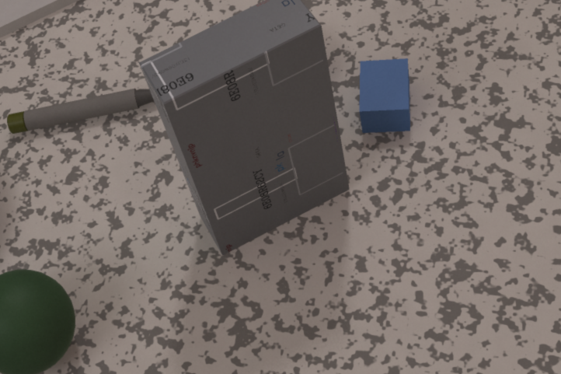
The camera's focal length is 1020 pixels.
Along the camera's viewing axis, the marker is 763 millimeters out.
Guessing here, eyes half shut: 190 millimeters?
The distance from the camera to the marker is 763 millimeters.
